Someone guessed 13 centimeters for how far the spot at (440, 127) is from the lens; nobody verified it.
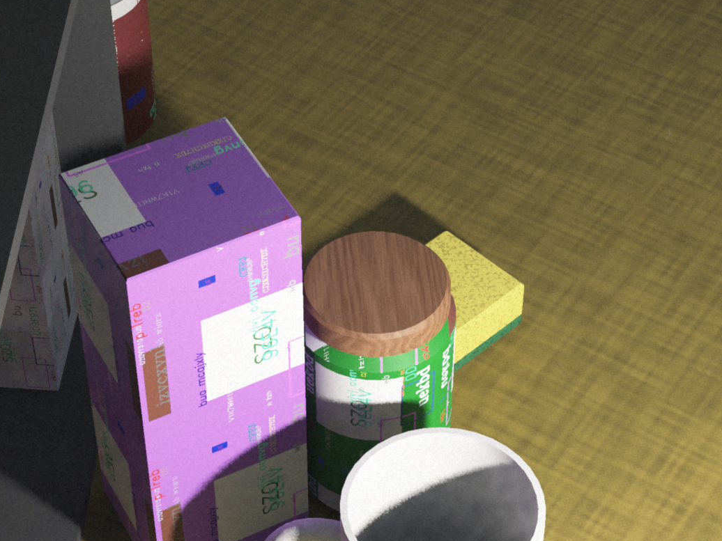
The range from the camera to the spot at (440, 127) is 115.6 centimeters.
